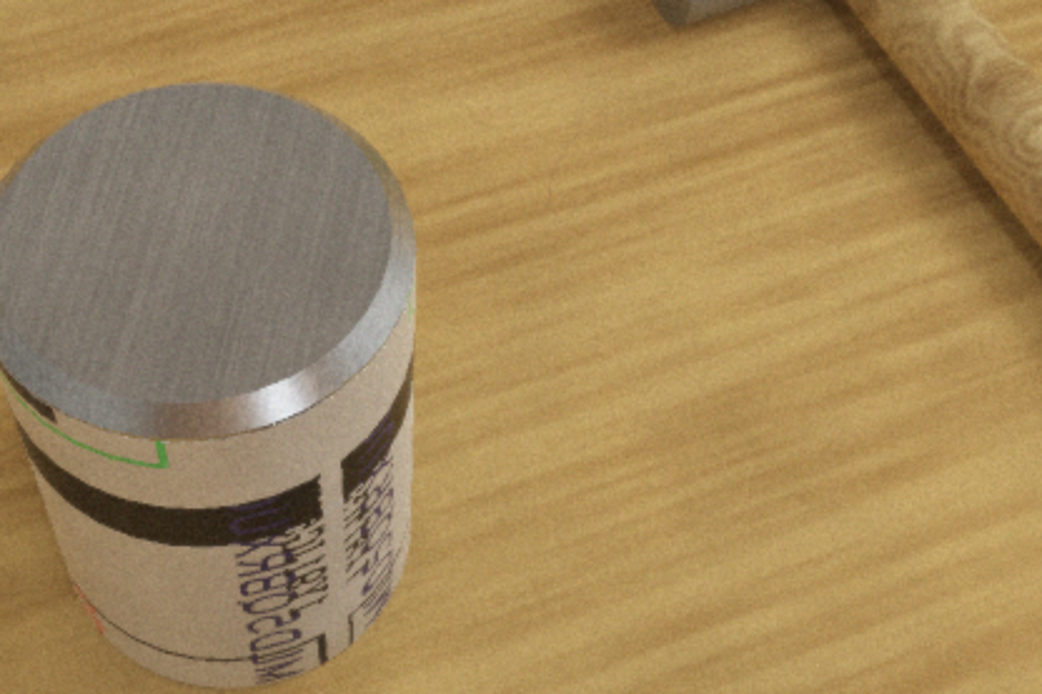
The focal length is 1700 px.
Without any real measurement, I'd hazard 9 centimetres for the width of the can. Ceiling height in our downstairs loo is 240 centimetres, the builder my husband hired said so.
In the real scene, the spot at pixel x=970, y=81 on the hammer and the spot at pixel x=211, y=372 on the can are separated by 24 centimetres, point to point.
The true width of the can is 7 centimetres.
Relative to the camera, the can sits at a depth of 27 centimetres.
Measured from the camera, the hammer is 42 centimetres away.
